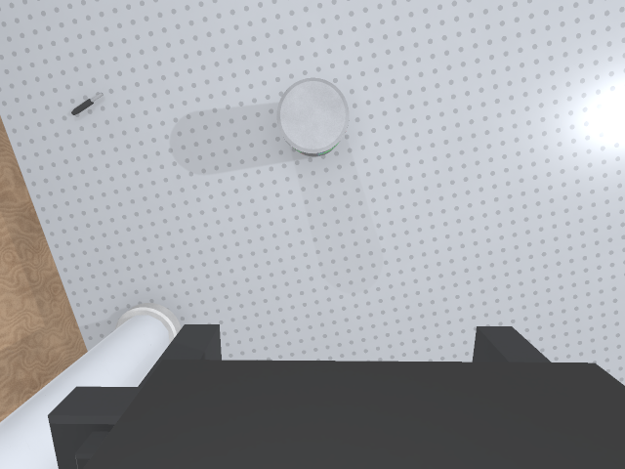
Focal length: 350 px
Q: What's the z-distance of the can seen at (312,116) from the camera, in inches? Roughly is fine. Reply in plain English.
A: The camera is separated from the can seen at (312,116) by 14 inches.
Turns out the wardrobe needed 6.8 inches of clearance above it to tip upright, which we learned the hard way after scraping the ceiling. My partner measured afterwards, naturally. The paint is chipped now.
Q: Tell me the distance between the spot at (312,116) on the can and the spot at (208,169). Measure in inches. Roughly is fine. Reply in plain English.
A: The spot at (312,116) on the can and the spot at (208,169) are 7 inches apart.
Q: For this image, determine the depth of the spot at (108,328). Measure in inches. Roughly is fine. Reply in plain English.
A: The range from the camera to the spot at (108,328) is 21 inches.
